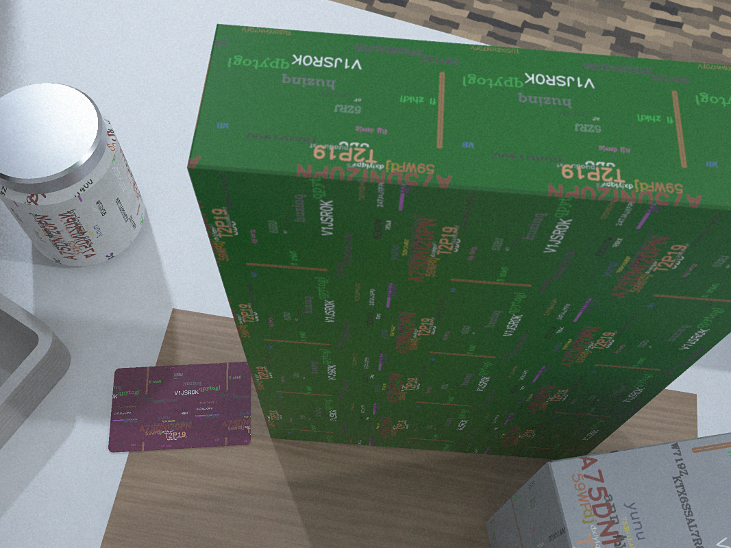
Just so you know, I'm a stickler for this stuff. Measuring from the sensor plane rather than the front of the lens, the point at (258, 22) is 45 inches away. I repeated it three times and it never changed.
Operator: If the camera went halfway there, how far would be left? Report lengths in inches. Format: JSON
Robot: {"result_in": 22.5}
